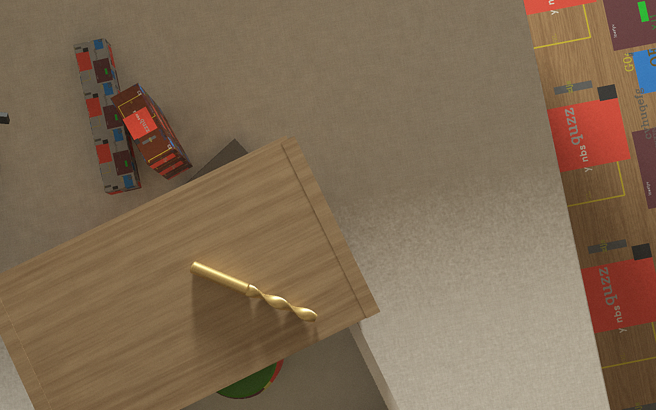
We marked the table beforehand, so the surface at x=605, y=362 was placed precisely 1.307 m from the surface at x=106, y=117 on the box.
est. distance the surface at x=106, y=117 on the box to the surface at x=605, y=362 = 1.307 m
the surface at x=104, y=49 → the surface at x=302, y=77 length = 0.274 m
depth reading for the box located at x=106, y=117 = 1.528 m
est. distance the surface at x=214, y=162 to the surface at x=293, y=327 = 0.687 m
